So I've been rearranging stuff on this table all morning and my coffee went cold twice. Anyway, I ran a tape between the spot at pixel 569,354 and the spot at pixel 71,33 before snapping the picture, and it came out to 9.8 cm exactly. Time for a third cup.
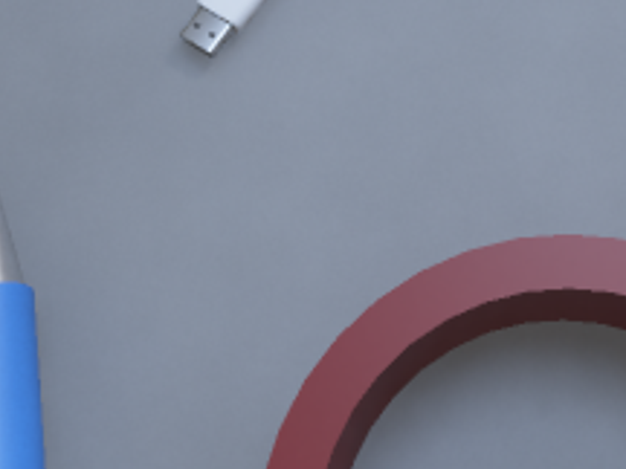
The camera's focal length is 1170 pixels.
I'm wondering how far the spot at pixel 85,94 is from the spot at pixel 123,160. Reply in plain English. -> I get 1.4 cm.
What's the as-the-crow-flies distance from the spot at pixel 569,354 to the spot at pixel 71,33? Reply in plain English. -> That's given as 9.8 cm.
